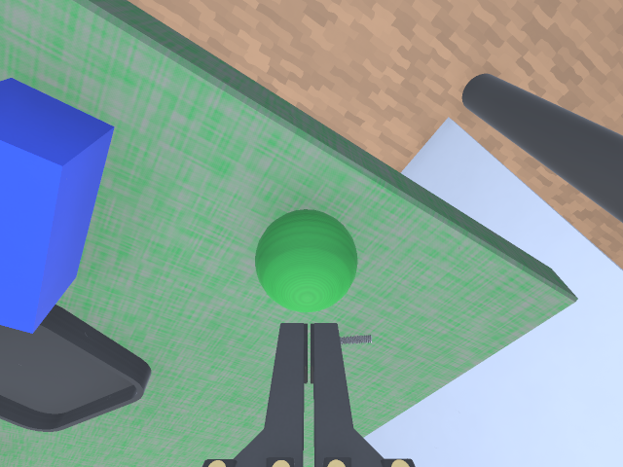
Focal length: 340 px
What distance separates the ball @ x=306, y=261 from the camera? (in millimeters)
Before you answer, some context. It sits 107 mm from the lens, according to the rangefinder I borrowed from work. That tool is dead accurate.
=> 107 mm
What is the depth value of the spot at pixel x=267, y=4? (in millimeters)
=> 647 mm
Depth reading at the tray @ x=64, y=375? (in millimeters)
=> 195 mm
